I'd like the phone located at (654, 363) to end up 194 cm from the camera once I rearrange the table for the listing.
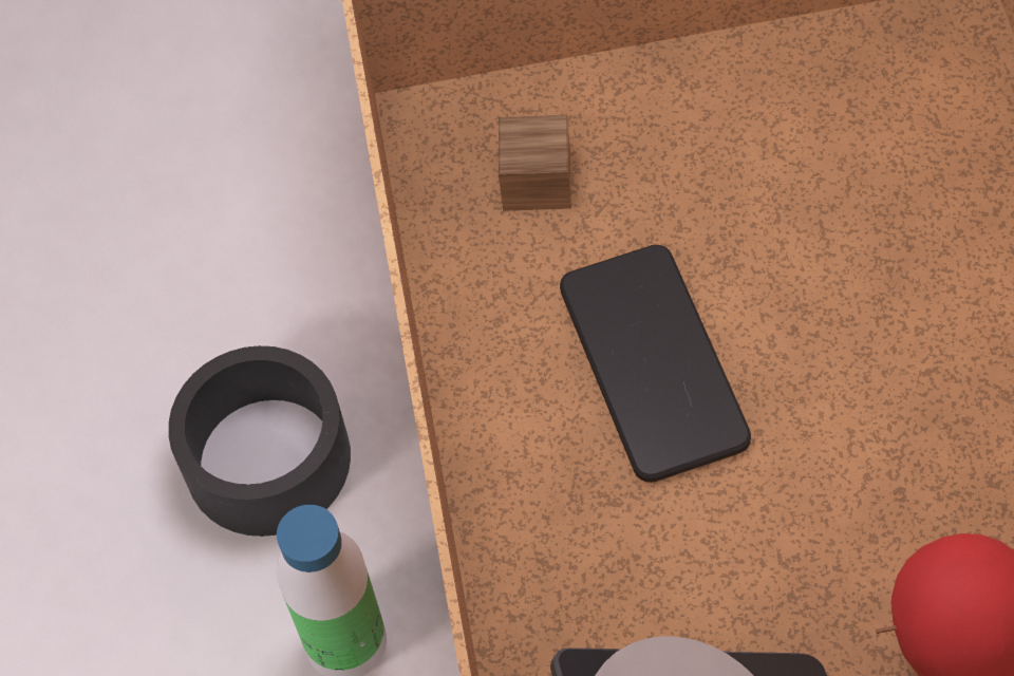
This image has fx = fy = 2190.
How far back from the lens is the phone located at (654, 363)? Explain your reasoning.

True span ≈ 6.8 cm
Endpoints: (599, 385), (709, 340)
Span in the image = sqrt((709 - 599)^2 + (385 - 340)^2) = 119 px
Depth = focal length * true span / span in the image = 2190 * 6.8 / 119 = 125.1 cm
